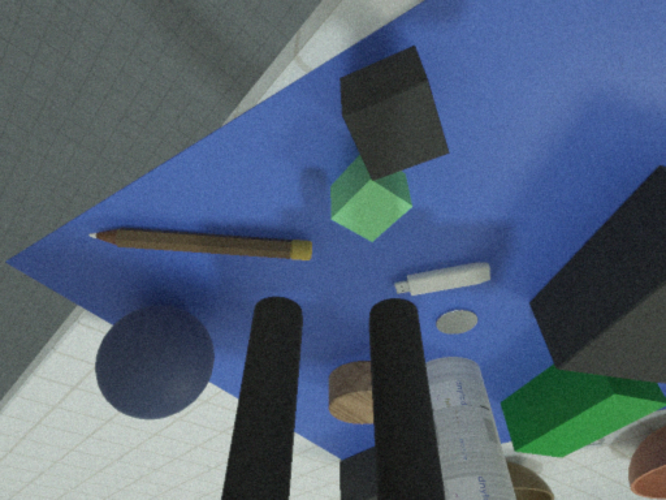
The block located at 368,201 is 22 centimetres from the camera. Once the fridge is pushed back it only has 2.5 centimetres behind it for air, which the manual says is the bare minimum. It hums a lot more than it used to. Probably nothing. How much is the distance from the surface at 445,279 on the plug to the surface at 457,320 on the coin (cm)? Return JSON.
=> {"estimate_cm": 5.9}
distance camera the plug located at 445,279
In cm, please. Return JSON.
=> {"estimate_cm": 29.7}
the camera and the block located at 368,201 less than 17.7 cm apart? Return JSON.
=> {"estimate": false}
